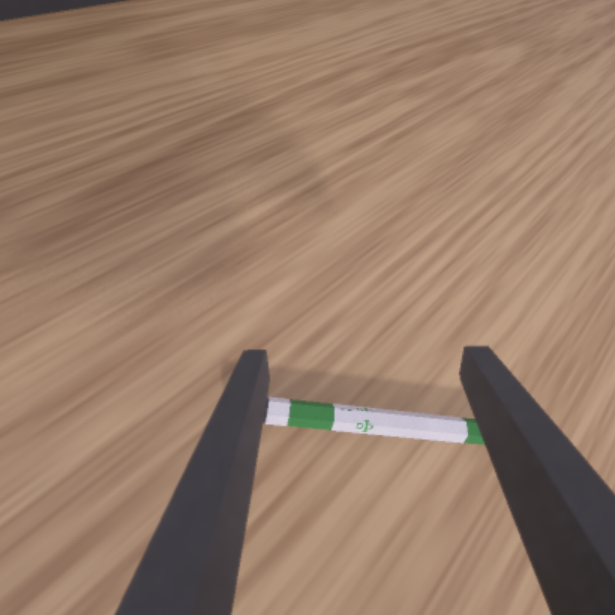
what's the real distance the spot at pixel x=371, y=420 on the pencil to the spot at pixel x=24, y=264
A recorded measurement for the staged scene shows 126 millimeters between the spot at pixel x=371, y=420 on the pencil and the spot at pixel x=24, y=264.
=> 126 millimeters.
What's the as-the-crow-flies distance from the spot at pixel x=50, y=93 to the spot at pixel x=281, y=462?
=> Approx. 185 millimeters.
